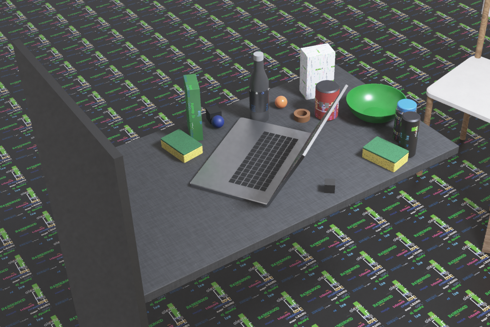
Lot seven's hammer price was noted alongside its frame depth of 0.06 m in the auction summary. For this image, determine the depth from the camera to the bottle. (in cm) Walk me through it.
Real size ≈ 5.8 cm
Edge pixels: (249, 86), (268, 86)
Size in pixels = 268 − 249 = 19 px
Focal length ≈ 760 px
Distance from the camera = focal length × real size / size in pixels = 760 × 5.8 / 19 = 232.0 cm
